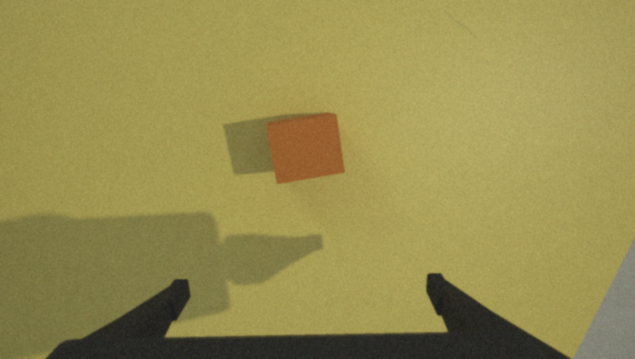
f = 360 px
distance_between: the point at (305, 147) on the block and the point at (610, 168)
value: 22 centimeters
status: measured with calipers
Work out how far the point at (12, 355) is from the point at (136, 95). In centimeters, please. 19.5 centimeters
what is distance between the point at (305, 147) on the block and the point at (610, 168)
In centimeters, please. 22 centimeters
